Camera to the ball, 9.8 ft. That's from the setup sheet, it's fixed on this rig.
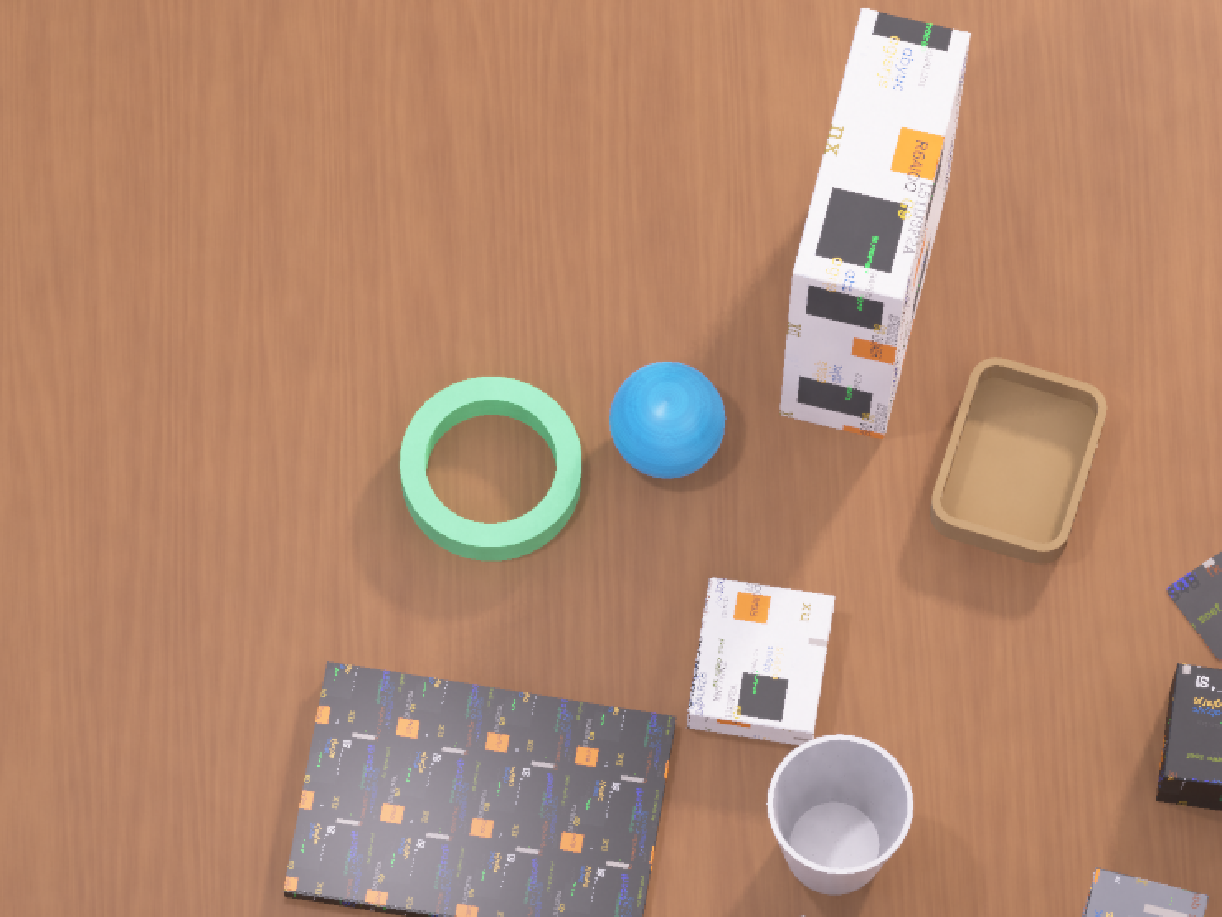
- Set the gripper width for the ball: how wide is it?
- 0.2 ft
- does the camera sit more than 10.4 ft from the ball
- nope
